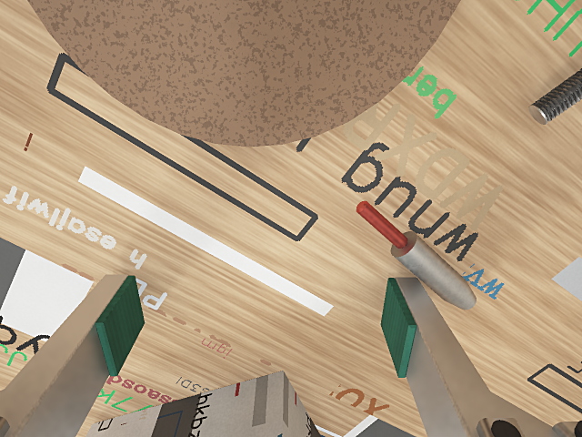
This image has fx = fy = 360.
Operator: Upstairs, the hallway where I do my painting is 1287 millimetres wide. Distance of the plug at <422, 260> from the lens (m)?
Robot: 0.099 meters
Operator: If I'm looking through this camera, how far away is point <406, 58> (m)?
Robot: 0.08 meters
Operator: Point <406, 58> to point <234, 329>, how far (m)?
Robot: 0.096 meters
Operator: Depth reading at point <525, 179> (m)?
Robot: 0.097 meters
